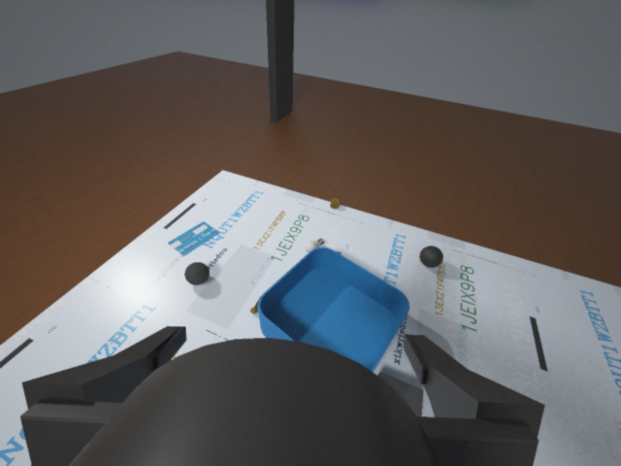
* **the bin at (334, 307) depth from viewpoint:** 45.4 centimeters
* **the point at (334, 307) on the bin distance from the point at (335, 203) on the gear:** 26.7 centimeters
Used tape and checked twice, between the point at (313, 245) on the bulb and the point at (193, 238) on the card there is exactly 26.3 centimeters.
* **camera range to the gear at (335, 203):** 68.6 centimeters
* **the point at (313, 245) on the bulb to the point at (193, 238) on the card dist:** 26.3 centimeters
